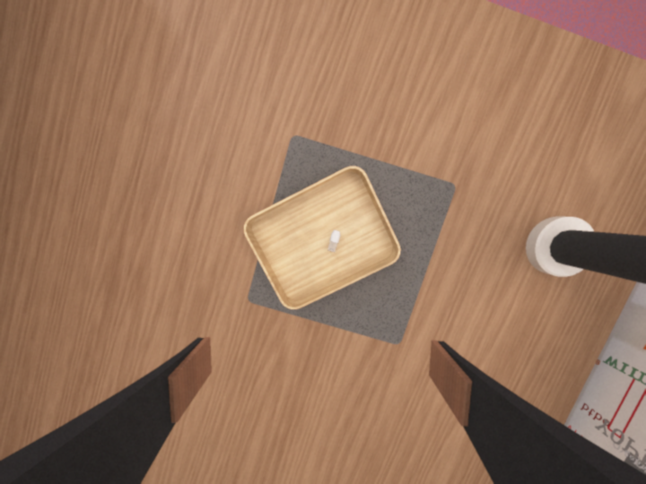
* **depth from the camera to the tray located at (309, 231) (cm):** 39.2
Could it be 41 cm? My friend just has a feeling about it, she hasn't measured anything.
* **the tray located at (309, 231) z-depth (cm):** 39.2
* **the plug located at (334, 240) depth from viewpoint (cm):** 38.2
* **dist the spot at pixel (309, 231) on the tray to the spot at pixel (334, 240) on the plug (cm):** 4.2
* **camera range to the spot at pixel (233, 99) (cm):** 37.4
